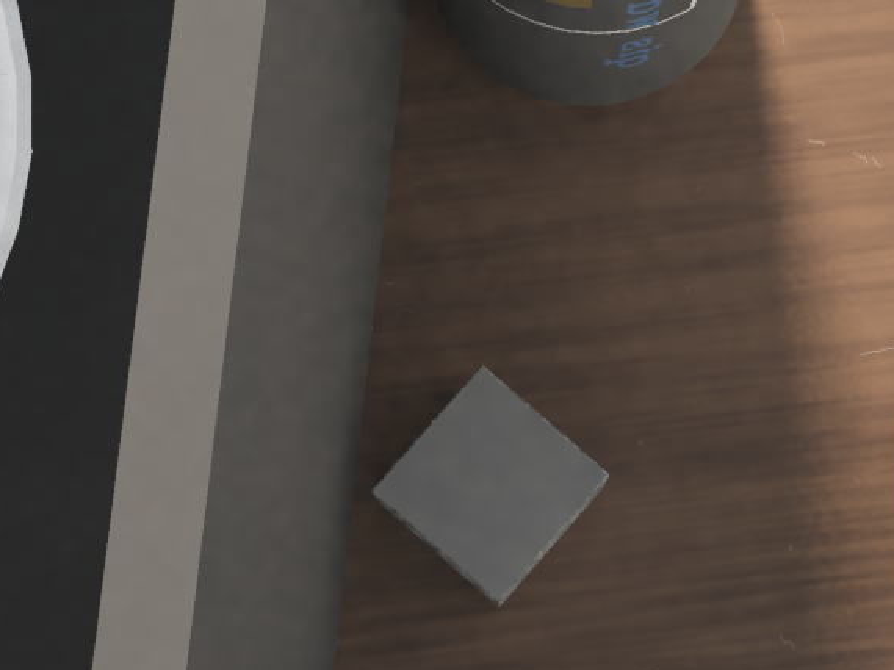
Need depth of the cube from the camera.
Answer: Maybe 17.4 inches.
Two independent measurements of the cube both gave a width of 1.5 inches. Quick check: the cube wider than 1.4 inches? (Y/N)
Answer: Y
